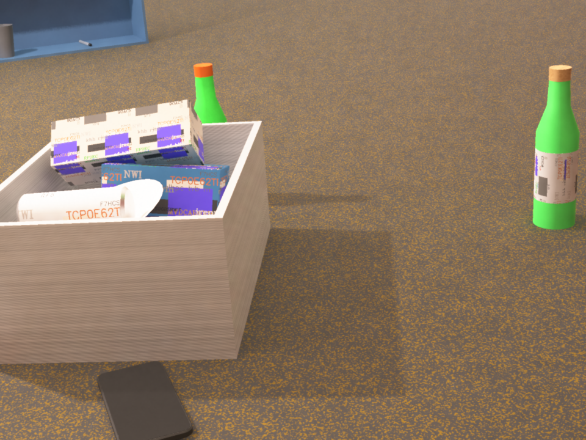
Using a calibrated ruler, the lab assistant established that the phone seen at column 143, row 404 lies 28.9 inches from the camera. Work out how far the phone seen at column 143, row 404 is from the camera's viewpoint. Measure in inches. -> 28.9 inches.
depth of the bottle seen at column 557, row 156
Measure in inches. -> 39.9 inches.
